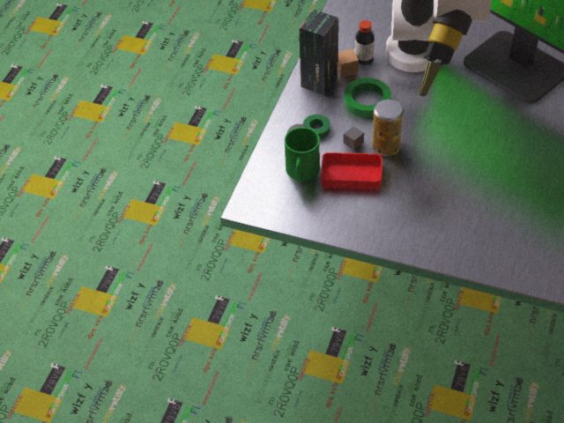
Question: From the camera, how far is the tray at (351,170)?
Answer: 7.5 feet.

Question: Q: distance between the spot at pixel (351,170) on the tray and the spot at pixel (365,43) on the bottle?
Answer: 1.2 feet.

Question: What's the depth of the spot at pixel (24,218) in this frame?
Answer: 10.2 feet.

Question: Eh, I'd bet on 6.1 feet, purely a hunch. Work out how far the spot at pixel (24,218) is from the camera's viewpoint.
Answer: 10.2 feet.

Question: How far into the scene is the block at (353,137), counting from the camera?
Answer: 7.6 feet.

